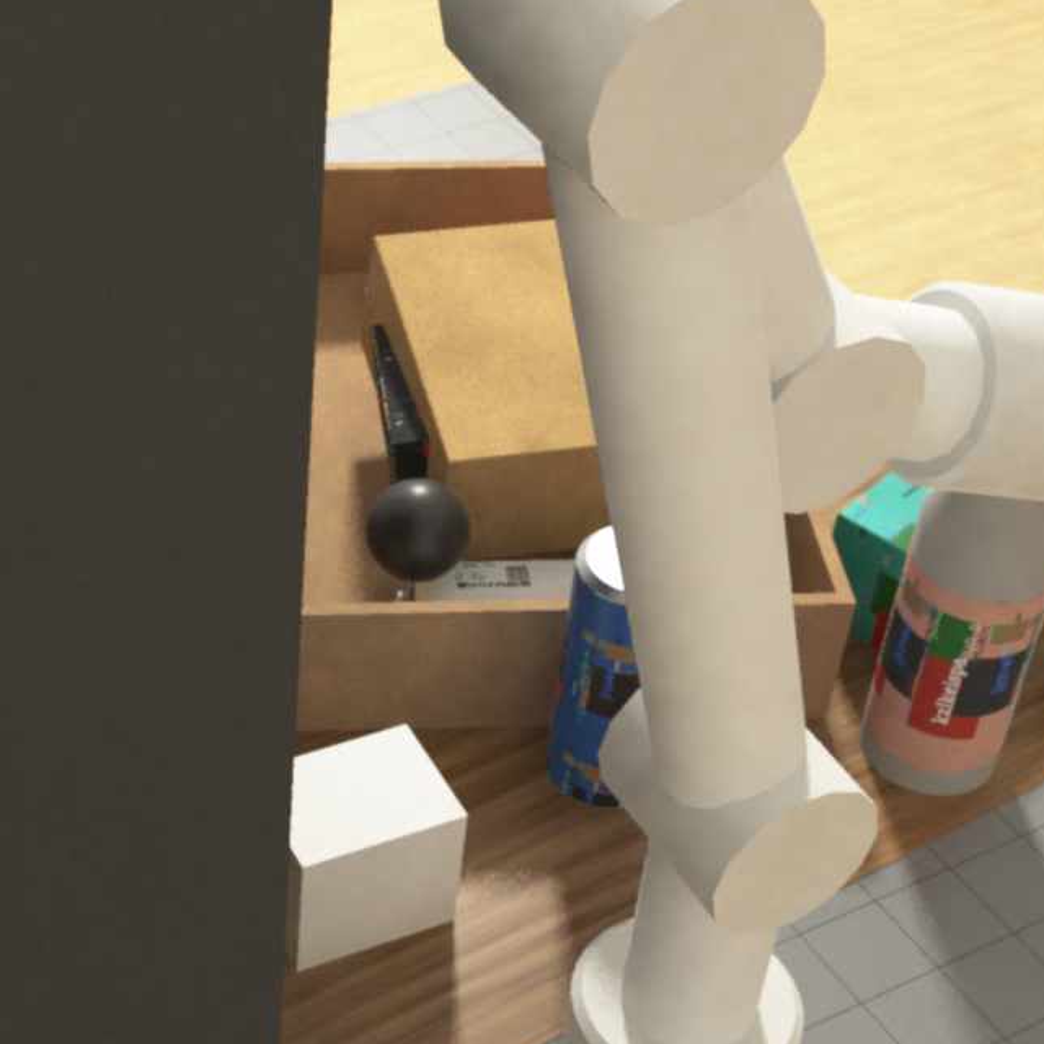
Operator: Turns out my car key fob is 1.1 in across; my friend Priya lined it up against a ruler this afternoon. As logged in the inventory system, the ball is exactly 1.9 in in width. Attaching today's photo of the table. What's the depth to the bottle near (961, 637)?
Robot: 41.5 in
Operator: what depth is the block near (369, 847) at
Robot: 39.4 in
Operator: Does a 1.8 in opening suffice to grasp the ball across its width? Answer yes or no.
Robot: no
